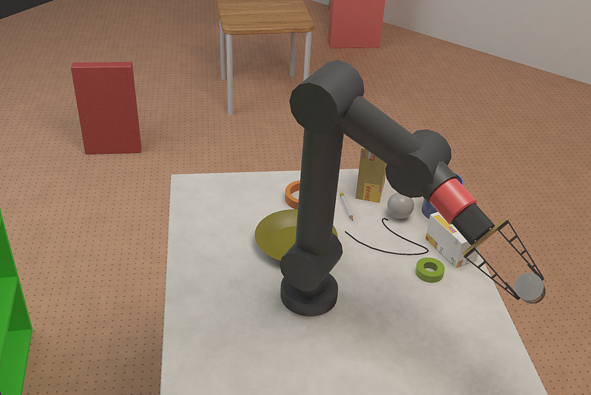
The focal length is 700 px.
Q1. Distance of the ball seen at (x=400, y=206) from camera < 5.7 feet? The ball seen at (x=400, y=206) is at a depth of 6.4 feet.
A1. Nope.

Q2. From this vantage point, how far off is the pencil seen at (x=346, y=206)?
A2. Around 6.6 feet.

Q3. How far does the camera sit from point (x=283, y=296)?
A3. Around 5.6 feet.

